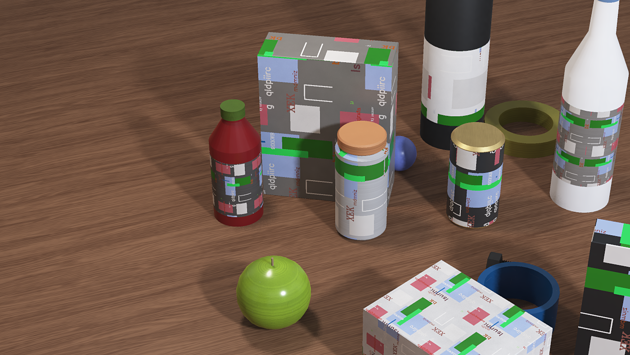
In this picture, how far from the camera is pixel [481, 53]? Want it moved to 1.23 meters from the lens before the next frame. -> ~1.55 meters
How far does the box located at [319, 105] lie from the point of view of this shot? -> ~1.45 meters
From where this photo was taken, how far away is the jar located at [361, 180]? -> ~1.4 meters
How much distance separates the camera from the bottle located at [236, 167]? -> ~1.43 meters
